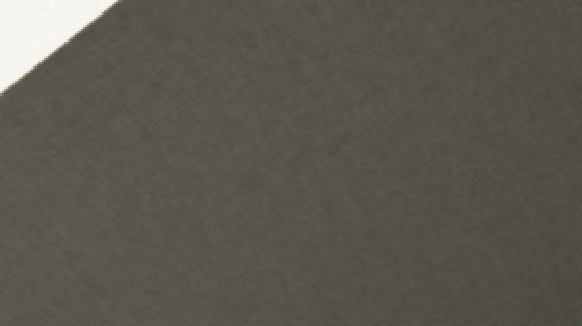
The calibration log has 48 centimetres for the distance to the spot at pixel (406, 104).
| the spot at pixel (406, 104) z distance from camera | 48 centimetres |
